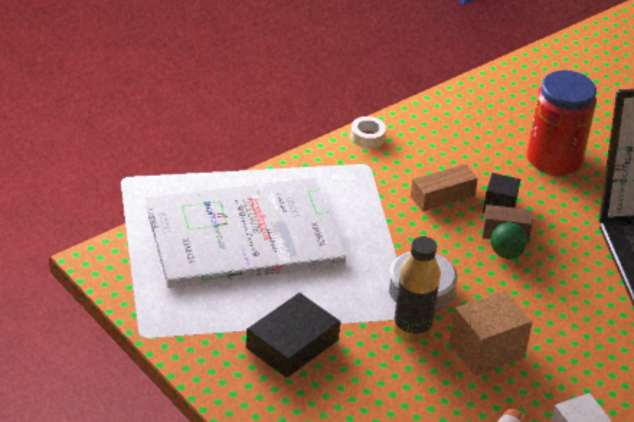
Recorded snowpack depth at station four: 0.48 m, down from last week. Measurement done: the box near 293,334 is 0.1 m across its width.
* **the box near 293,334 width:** 0.1 m
